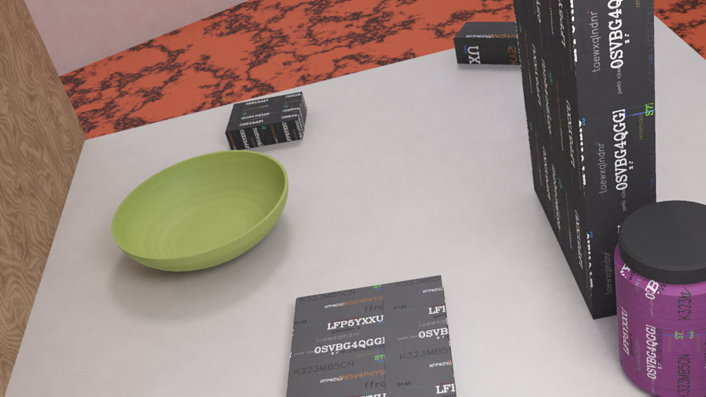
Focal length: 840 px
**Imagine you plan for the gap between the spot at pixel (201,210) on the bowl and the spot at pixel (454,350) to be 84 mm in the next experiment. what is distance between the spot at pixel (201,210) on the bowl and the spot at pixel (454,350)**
357 mm.

